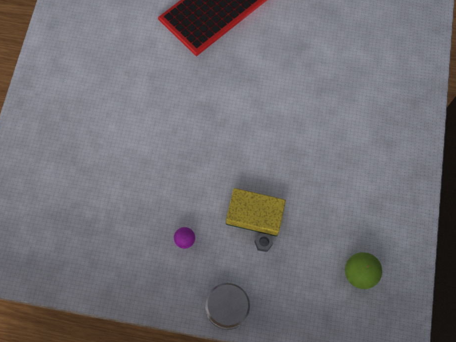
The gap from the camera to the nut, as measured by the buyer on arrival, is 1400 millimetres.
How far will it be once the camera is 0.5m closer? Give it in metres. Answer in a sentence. Going by the figure you gave, it's 0.9m.
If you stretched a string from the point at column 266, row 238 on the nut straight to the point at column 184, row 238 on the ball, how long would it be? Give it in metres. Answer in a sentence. As the crow flies, the point at column 266, row 238 on the nut to the point at column 184, row 238 on the ball is 0.17m.
